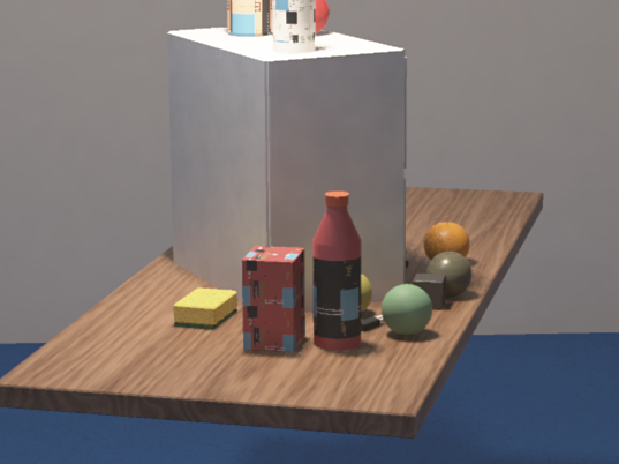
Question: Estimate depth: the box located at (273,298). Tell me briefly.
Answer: Approximately 7.9 feet.

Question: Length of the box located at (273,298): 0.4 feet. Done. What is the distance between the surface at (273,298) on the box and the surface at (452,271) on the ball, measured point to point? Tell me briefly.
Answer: Straight line: 1 foot.

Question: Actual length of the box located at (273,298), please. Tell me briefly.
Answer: 0.4 feet.

